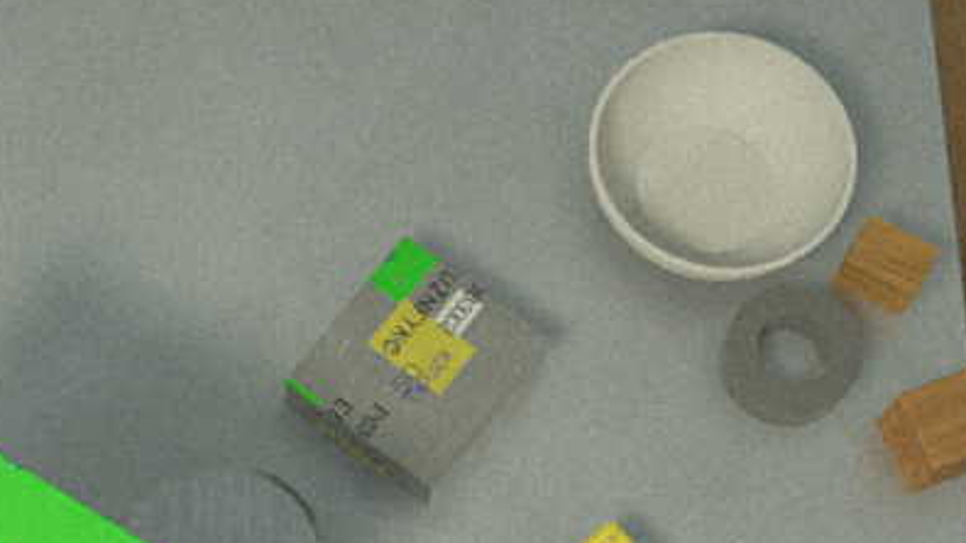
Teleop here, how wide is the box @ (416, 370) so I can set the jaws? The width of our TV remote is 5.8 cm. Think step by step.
Depth ≈ 83.8 cm
Edges: (342, 311), (490, 427)
Apparent size = √((490 − 342)² + (427 − 311)²) = 188 px
Focal length ≈ 1980 px
Real size = depth × apparent size / focal length = 83.8 × 188 / 1980 = 8.0 cm
